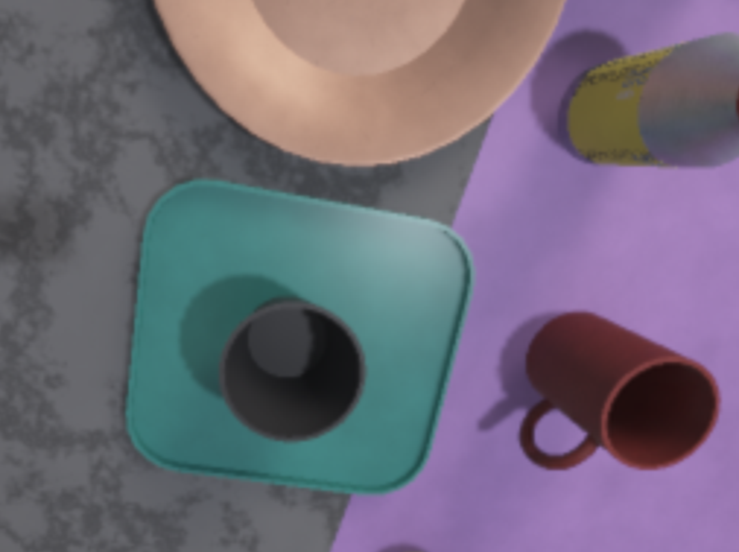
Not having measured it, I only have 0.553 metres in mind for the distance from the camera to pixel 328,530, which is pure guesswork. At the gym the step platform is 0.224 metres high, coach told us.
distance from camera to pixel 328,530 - 0.477 metres
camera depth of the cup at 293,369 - 0.443 metres
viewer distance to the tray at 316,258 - 0.437 metres
